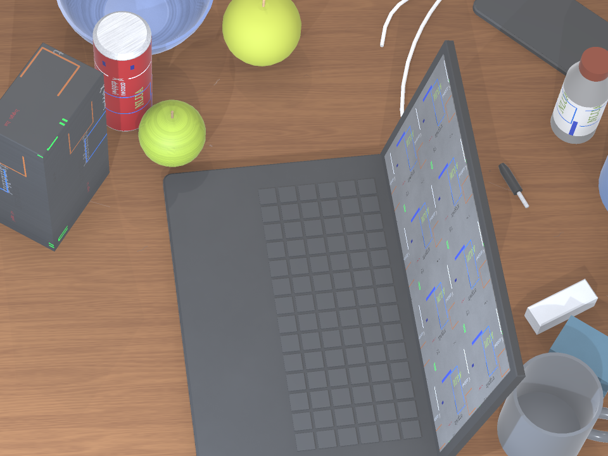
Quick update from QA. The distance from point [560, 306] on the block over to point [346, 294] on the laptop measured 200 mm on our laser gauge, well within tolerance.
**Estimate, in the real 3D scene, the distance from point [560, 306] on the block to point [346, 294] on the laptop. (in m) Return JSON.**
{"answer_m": 0.2}

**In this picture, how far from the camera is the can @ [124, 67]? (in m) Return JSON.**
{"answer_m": 1.68}

